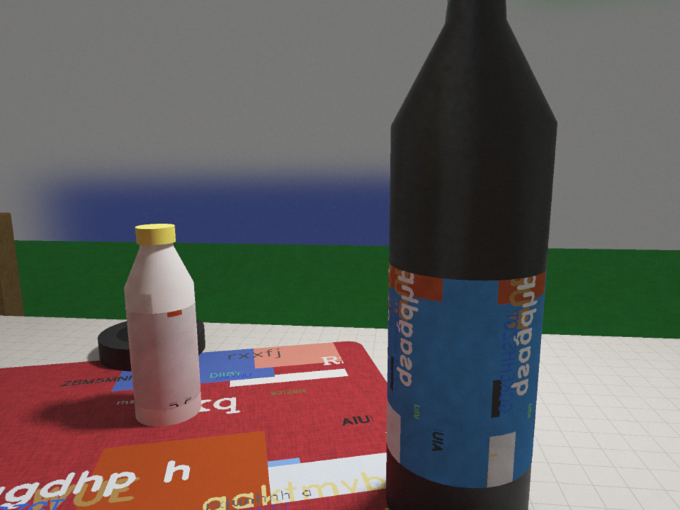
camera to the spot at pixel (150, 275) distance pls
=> 38.8 centimeters
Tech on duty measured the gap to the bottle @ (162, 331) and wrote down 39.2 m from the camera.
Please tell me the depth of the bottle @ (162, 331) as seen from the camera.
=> About 39.2 centimeters, going by the photo. Is 39.2 m a typo?
